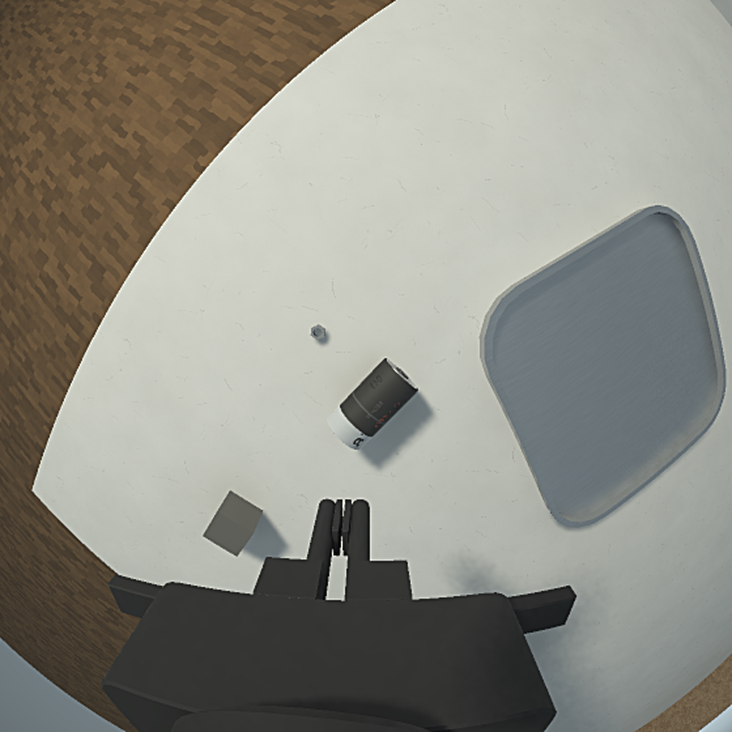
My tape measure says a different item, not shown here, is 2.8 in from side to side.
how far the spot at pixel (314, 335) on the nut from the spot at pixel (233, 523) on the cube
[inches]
6.4
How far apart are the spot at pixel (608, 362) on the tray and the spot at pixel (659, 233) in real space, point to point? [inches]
5.2
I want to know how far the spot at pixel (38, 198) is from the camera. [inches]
36.8
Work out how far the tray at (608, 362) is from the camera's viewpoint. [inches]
10.8
